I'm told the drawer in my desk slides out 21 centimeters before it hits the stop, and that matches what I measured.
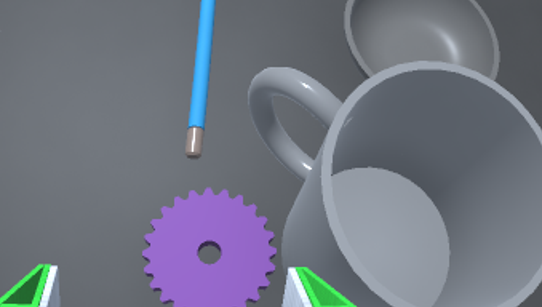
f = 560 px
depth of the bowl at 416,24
29.4 centimeters.
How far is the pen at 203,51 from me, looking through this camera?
27.1 centimeters.
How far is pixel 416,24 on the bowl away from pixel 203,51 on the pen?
11.6 centimeters.
